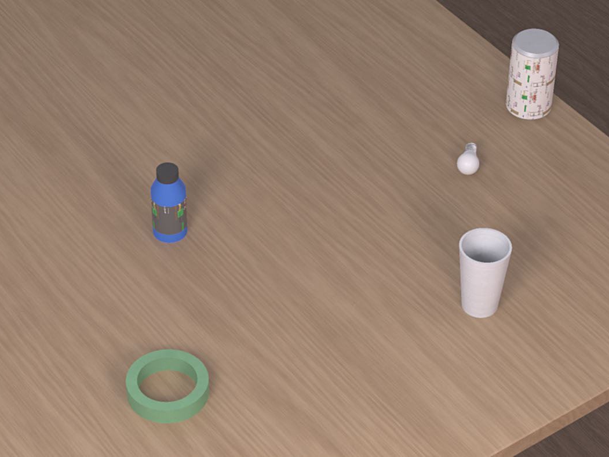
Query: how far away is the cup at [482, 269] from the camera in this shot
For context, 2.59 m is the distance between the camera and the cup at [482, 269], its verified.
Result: 2.59 m.
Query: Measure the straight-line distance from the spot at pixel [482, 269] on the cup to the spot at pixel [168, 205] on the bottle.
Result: 0.43 m.
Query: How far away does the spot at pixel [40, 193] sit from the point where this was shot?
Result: 2.83 m.
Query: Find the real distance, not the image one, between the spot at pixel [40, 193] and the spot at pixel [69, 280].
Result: 0.18 m.
